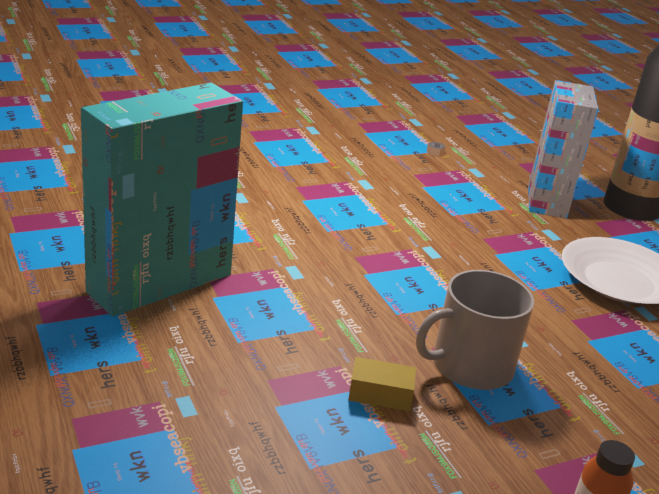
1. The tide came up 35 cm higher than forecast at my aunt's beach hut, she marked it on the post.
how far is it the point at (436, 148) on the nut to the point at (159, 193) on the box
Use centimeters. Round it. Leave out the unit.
62
